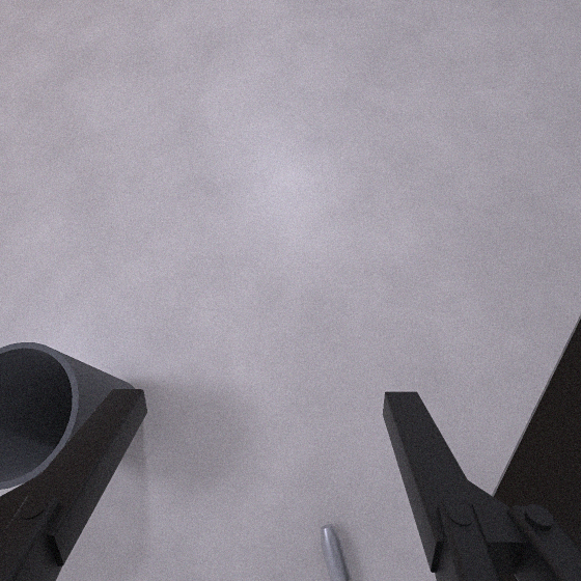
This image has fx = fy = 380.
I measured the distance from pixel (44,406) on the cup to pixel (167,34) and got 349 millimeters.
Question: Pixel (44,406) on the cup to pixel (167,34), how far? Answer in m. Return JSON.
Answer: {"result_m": 0.349}

